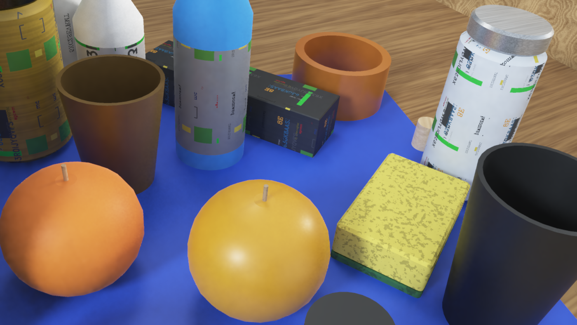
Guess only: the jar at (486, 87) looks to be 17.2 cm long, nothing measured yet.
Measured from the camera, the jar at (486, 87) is 37.1 cm away.
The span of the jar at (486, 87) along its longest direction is 12.8 cm.
